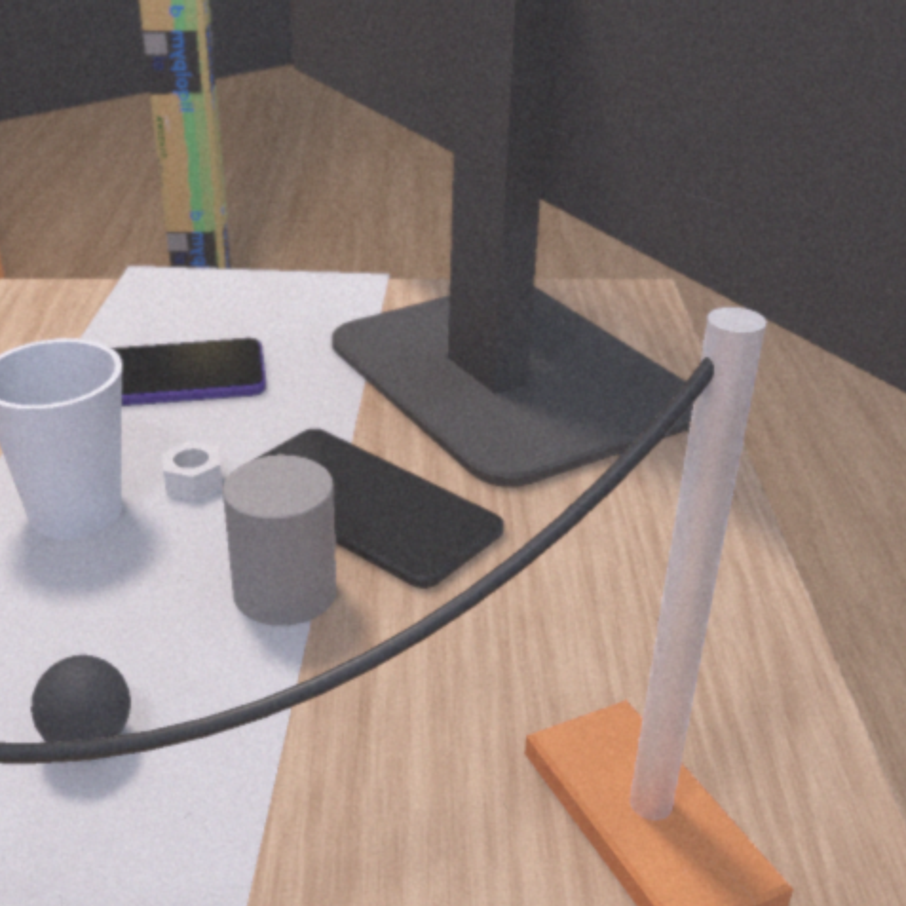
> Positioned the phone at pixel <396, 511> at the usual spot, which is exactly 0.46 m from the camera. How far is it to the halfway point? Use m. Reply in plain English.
That comes to 0.23 m.
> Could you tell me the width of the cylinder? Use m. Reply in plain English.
The width across the cylinder works out to 0.036 m.
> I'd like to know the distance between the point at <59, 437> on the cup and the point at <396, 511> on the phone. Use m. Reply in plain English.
The direct distance between the point at <59, 437> on the cup and the point at <396, 511> on the phone works out to 0.132 m.
